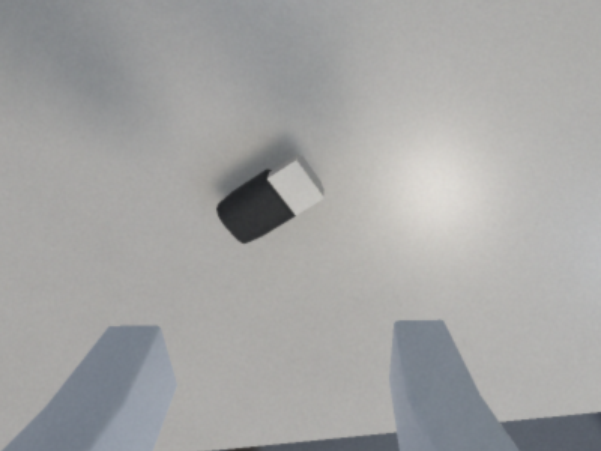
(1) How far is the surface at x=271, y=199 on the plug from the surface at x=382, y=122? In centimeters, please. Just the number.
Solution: 4.2
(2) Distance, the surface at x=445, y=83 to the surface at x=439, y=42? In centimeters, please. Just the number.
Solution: 1.2
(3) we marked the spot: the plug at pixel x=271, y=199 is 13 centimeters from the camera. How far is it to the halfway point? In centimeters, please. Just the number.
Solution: 6.5
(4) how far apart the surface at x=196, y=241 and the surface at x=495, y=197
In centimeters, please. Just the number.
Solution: 10.3
